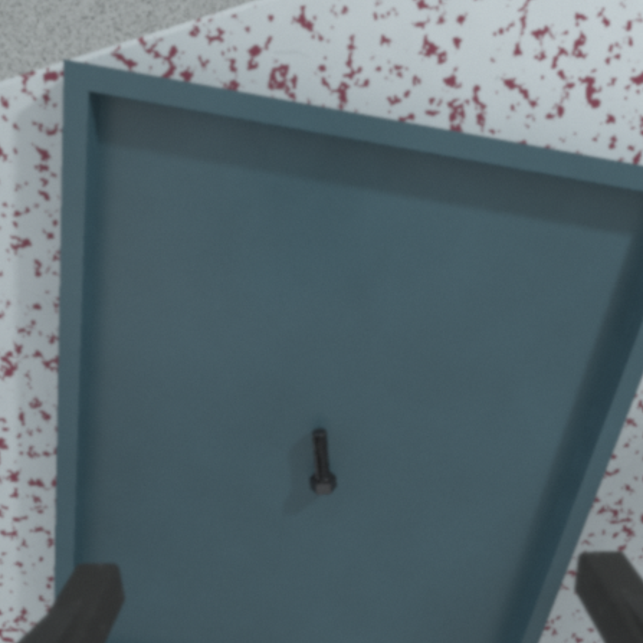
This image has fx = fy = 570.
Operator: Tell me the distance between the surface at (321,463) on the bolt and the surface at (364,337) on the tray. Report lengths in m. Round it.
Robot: 0.05 meters
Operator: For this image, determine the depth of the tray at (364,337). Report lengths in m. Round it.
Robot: 0.21 meters
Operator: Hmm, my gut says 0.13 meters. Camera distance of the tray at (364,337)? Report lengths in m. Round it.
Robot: 0.21 meters
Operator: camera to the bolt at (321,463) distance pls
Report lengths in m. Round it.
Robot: 0.21 meters
